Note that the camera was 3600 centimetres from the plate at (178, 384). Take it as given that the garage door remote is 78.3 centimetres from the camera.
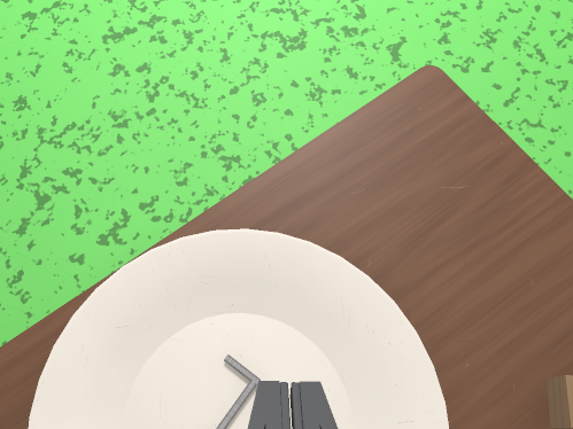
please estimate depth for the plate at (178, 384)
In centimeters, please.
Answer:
I think there's been a mix-up: it looks like 39 centimetres, not 3600 centimetres.
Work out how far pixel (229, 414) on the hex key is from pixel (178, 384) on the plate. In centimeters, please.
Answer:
4.1 centimetres
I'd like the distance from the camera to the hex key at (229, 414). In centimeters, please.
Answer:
37.9 centimetres
